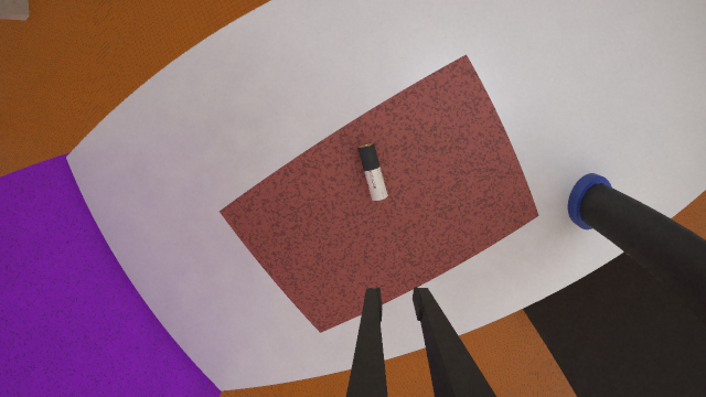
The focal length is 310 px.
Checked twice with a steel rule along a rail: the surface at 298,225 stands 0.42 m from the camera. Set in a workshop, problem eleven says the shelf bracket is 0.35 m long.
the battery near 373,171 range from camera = 0.37 m
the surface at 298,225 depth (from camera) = 0.42 m
